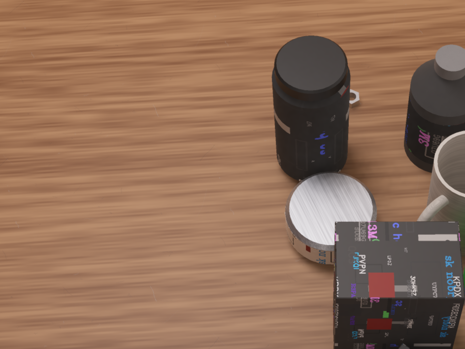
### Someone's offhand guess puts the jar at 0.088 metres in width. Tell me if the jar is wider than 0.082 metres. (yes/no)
No

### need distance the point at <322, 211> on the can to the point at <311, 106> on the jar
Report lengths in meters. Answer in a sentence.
As the crow flies, the point at <322, 211> on the can to the point at <311, 106> on the jar is 0.109 metres.

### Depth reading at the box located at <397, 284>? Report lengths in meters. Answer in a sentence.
The box located at <397, 284> has a depth from the camera of 0.82 metres.

